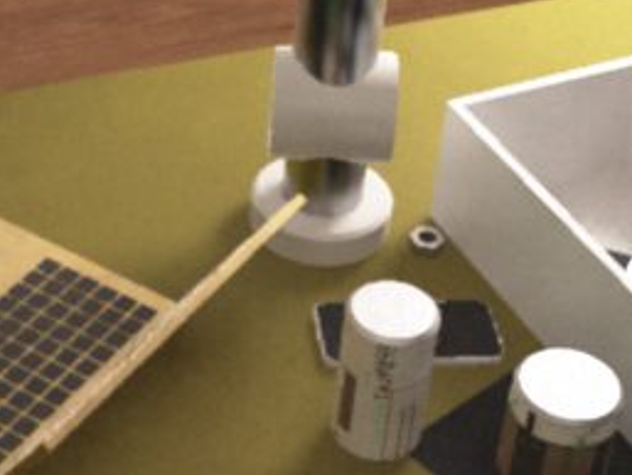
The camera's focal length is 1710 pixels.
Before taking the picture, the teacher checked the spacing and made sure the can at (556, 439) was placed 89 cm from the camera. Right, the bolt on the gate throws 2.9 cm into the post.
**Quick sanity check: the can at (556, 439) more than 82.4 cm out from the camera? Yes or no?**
Yes

